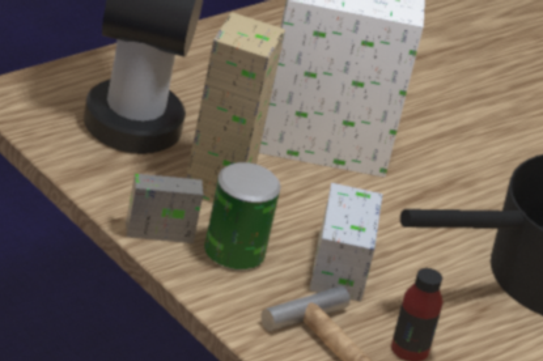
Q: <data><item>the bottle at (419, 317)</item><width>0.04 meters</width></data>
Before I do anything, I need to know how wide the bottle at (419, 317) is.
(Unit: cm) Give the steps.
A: True size = 4.0 cm, as given
Answer: 4.0 cm
